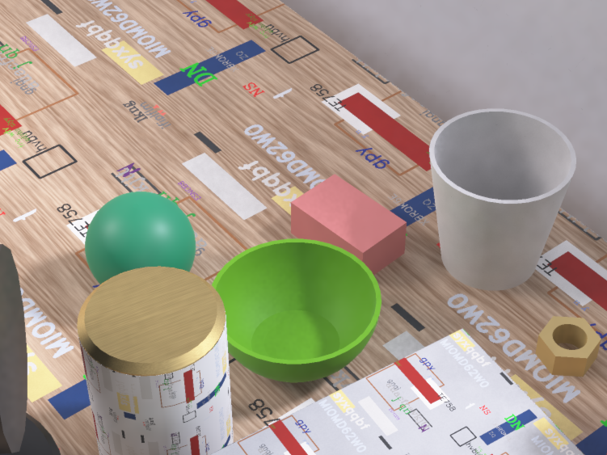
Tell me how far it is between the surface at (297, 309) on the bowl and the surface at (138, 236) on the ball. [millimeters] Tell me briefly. It's about 108 mm.
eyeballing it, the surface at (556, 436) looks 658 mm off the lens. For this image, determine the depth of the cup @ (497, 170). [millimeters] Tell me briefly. About 849 mm.
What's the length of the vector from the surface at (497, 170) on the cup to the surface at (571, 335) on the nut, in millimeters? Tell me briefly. Approximately 121 mm.
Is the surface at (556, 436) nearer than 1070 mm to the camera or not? Yes.
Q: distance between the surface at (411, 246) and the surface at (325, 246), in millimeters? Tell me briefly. Around 84 mm, point to point.
